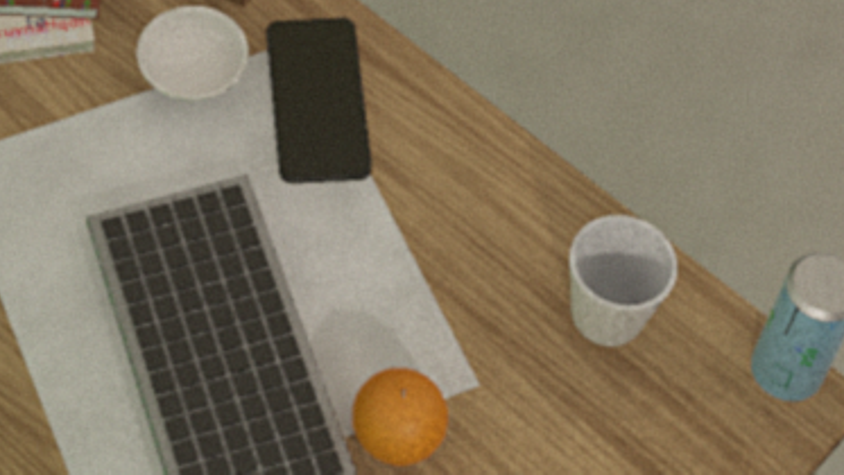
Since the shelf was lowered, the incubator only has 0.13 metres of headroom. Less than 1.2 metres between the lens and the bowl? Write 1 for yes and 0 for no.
0
